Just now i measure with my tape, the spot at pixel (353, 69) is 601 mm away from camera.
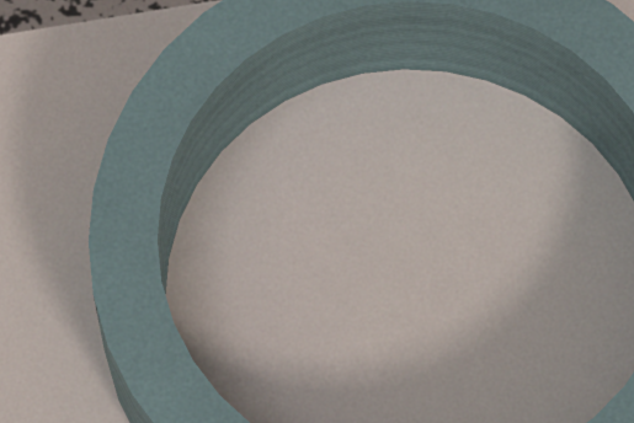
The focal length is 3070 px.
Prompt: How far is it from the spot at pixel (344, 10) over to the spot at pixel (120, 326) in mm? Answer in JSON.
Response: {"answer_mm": 75}

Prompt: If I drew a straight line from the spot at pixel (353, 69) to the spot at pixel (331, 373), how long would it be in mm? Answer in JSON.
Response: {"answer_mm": 62}

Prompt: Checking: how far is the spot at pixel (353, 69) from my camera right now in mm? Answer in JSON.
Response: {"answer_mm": 601}

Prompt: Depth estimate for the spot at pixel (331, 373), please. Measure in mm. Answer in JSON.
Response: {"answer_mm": 580}

